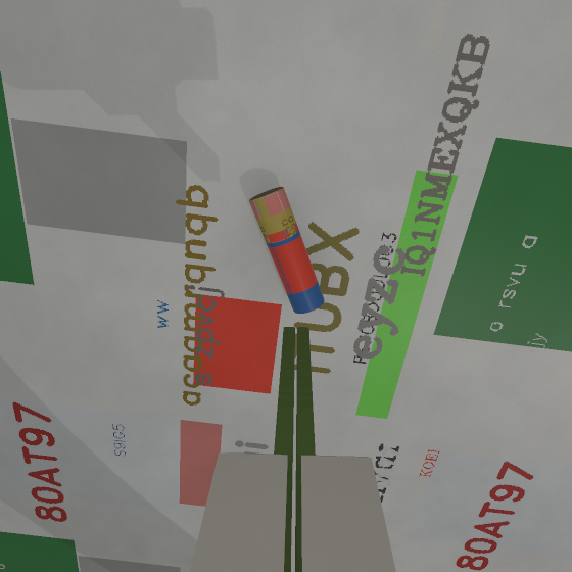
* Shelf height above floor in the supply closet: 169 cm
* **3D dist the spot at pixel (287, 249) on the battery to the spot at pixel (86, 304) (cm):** 12.9
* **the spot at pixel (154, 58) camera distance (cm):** 16.9
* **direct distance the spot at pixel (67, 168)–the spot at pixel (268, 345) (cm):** 14.5
